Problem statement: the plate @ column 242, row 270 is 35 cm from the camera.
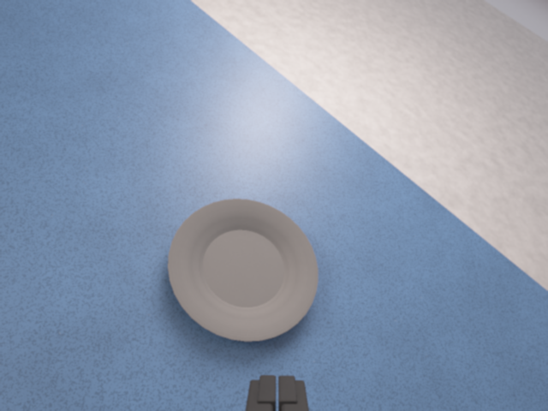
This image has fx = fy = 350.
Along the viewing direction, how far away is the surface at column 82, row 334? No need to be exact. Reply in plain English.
Seen from the camera, the surface at column 82, row 334 lies at a depth of 28 cm.

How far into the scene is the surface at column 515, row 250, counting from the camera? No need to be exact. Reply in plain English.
The camera is separated from the surface at column 515, row 250 by 165 cm.

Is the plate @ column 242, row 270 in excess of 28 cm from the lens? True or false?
true

